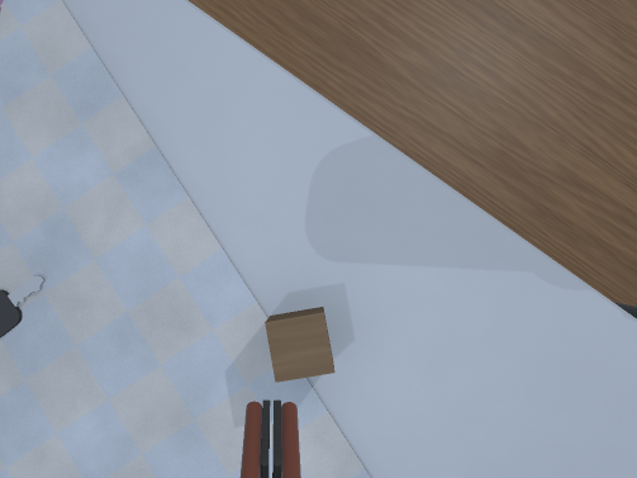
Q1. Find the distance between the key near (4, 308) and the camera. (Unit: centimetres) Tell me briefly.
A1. About 29.7cm.

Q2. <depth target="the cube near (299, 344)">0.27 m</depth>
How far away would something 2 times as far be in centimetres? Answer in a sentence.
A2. That would be 54cm.

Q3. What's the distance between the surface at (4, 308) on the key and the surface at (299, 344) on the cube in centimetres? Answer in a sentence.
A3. I get 16.4cm.

